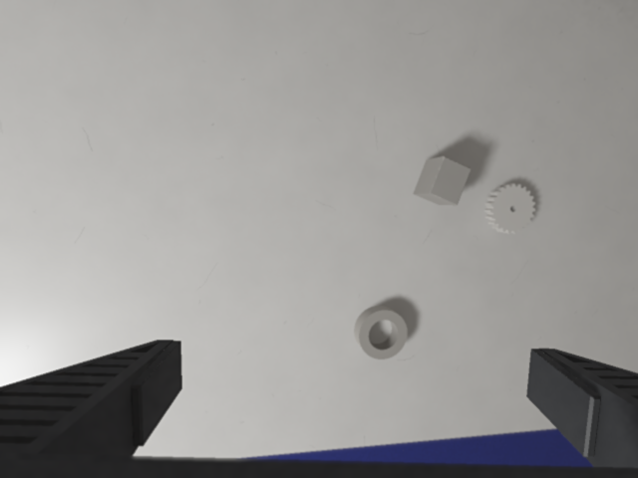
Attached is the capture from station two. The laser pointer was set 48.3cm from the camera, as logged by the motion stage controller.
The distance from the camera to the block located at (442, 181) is 40.4cm.
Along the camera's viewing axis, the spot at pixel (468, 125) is 44.6cm out.
